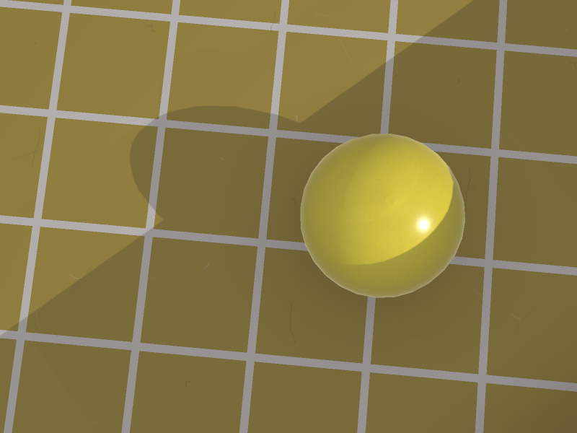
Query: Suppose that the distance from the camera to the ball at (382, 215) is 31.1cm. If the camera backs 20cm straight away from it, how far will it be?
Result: 51.1cm
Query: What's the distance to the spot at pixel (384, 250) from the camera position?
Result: 31.3cm
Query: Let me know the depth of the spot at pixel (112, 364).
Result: 36.1cm
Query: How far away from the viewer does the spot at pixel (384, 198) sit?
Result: 31.1cm
